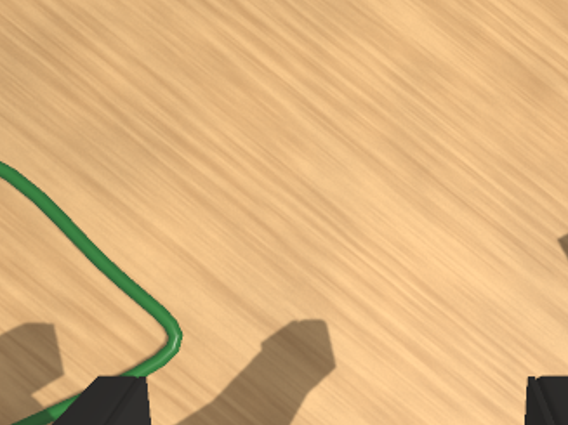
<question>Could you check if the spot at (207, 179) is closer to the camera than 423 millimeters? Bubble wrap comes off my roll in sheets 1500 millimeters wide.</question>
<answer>yes</answer>
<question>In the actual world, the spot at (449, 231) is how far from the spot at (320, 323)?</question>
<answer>60 millimeters</answer>
